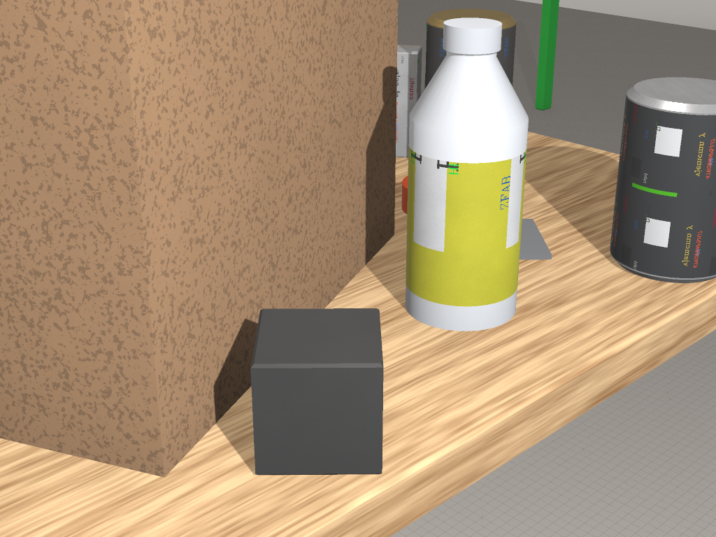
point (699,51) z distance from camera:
454.4 cm
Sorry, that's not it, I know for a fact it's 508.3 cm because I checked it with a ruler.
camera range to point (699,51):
508.3 cm
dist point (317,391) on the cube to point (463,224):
17.5 cm
